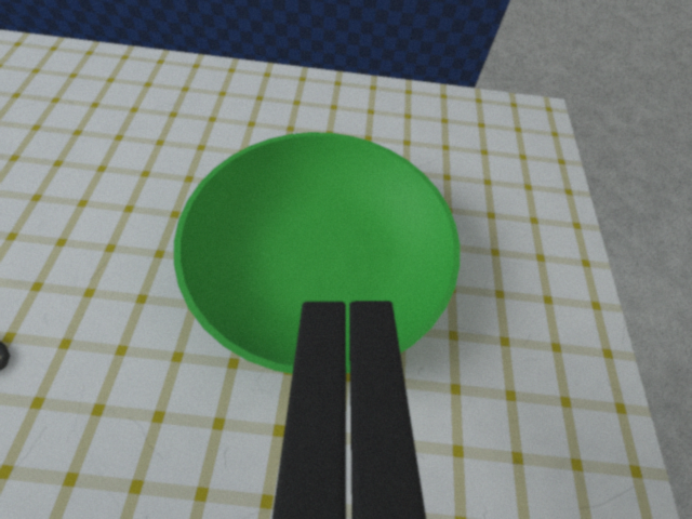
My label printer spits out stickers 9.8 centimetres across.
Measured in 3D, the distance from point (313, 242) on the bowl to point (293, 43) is 42.7 centimetres.
